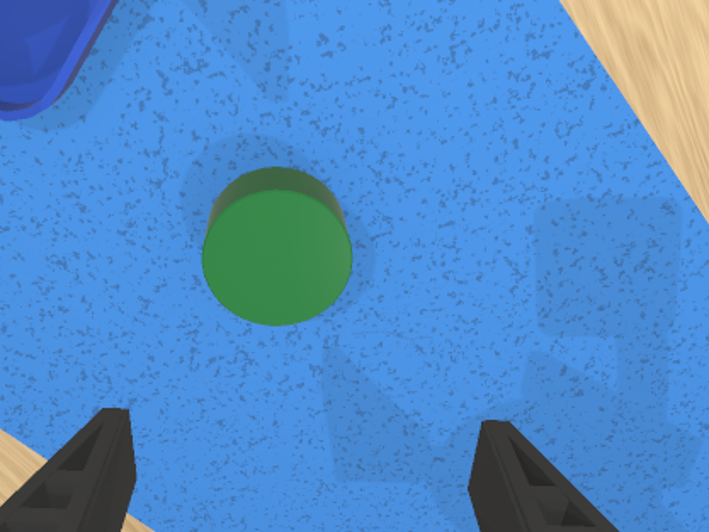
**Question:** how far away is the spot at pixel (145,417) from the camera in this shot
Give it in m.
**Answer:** 0.227 m

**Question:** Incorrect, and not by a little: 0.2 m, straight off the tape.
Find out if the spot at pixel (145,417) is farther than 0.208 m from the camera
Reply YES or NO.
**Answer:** NO

